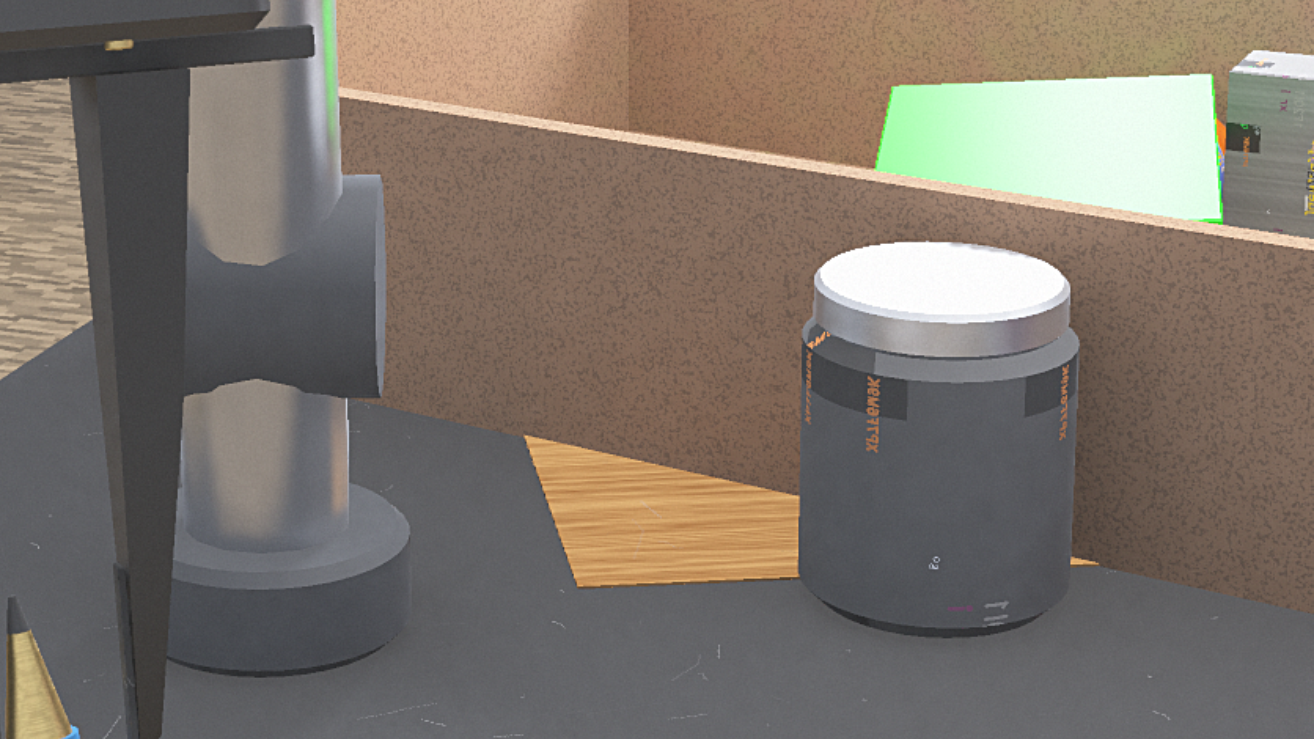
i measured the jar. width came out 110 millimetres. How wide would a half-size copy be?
55 millimetres
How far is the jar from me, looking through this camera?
approx. 1284 millimetres
